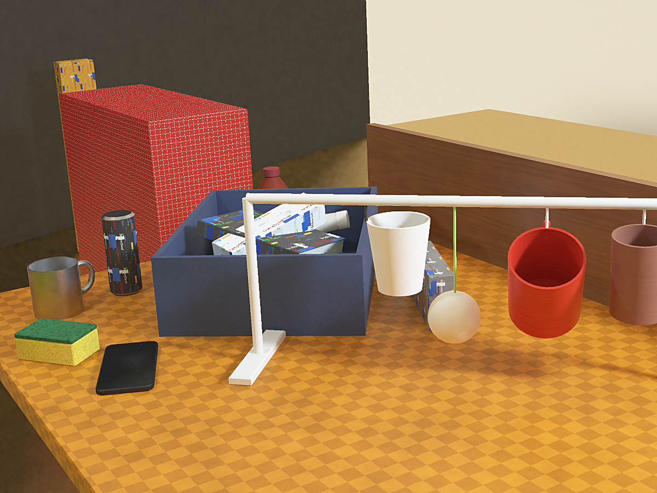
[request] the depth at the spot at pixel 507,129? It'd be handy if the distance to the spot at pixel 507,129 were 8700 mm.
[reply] It's roughly 6723 mm from the lens.
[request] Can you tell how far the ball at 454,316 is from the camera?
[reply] 1162 mm, roughly.
